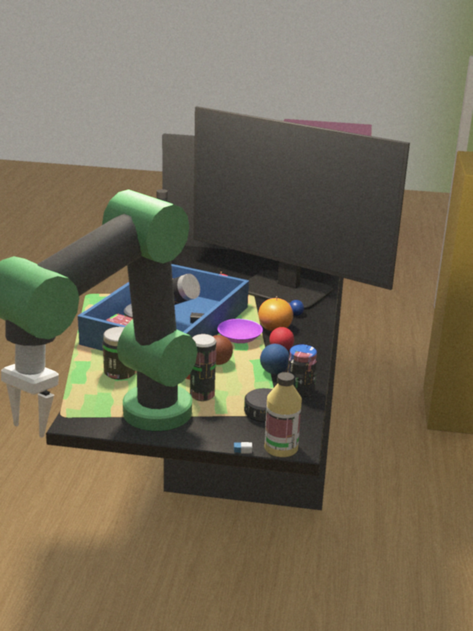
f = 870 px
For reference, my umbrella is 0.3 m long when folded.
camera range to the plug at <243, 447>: 1.6 m
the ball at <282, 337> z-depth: 2 m
